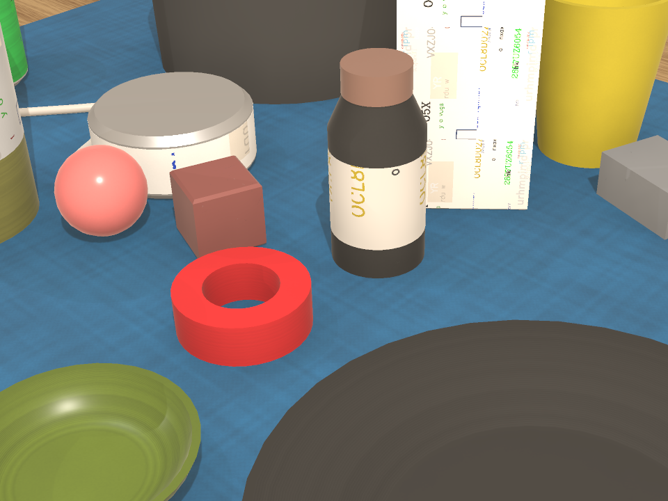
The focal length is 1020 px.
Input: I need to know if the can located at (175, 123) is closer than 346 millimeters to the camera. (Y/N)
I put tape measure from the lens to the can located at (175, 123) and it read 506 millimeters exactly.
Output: N.
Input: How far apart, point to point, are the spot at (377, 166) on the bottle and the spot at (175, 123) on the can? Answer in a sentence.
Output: A string stretched from the spot at (377, 166) on the bottle to the spot at (175, 123) on the can would measure 132 millimeters.
